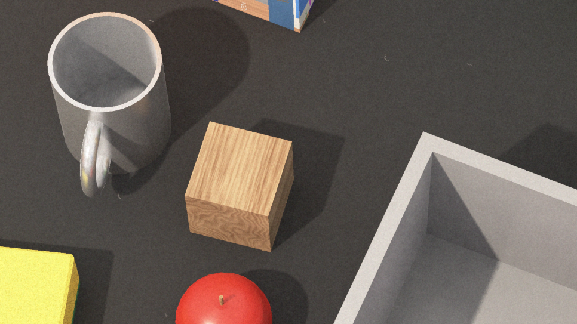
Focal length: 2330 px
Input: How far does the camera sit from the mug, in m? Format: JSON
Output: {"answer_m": 1.55}
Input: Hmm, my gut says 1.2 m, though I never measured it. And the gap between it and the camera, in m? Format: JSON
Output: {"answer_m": 1.55}
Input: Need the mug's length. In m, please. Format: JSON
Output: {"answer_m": 0.11}
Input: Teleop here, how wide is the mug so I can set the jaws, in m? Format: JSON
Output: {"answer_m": 0.07}
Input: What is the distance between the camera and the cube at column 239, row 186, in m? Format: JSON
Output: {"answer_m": 1.46}
